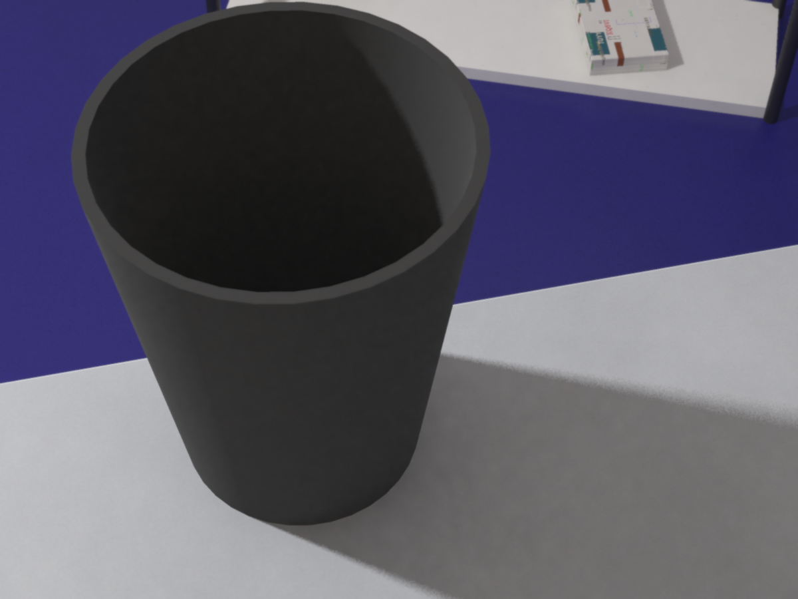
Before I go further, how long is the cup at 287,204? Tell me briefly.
Estimated 0.125 metres.
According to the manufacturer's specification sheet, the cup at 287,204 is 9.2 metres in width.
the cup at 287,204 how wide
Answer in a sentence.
Roughly 0.085 metres. The 9.2 metres figure must have the wrong number or unit.
